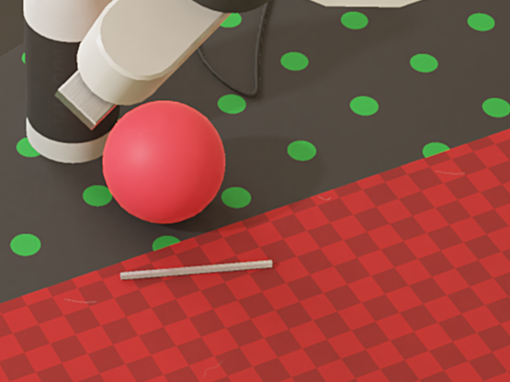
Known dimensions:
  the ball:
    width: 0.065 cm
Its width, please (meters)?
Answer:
It looks closer to 0.065 meters, so I'd double-check that 0.065 cm.
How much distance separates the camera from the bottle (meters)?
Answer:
1.154 meters
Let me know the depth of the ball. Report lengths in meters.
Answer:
1.14 meters
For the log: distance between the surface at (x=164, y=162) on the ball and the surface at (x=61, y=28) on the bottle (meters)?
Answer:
0.091 meters
